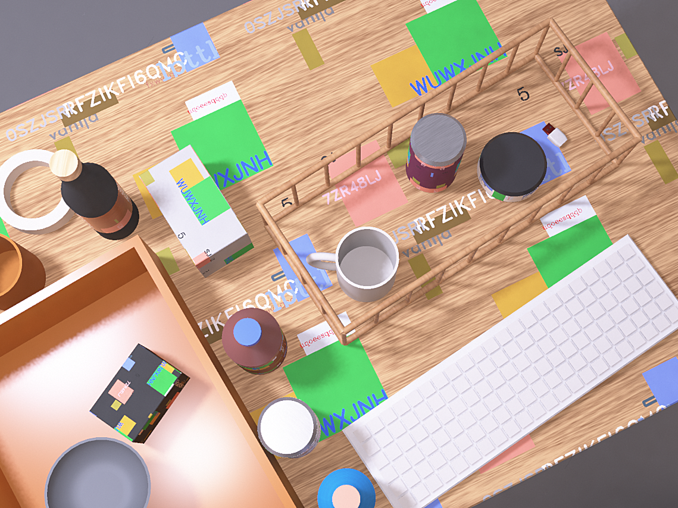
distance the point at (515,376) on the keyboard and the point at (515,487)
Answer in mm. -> Roughly 698 millimetres.
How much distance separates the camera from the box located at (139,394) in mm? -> Roughly 1150 millimetres.
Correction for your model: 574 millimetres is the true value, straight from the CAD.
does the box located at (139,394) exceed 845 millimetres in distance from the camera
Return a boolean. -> False
